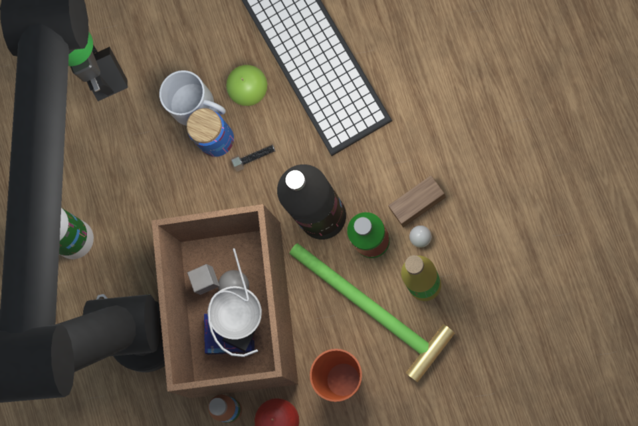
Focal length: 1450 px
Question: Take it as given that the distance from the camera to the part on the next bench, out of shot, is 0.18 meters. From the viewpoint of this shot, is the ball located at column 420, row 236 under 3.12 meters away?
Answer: Yes

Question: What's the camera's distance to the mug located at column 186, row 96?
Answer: ~2.74 meters

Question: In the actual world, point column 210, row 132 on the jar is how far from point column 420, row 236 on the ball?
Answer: ~0.42 meters

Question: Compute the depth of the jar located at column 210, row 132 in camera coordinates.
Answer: ~2.61 meters

